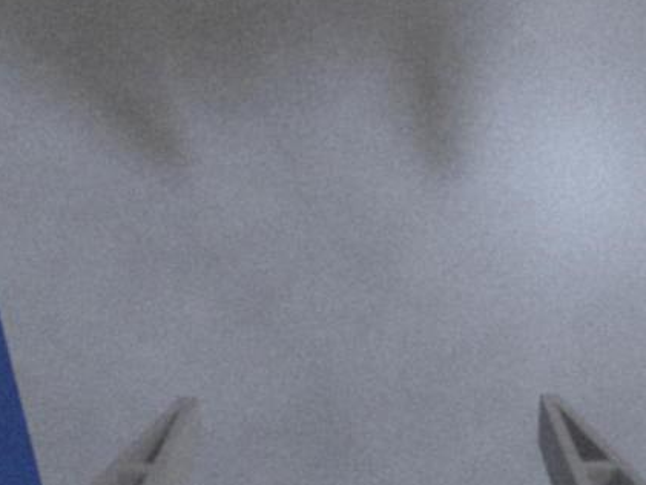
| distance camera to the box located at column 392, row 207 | 18.7 centimetres |
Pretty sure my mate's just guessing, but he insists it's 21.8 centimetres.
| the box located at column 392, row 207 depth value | 18.7 centimetres |
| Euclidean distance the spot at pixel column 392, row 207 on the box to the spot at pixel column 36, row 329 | 10.2 centimetres |
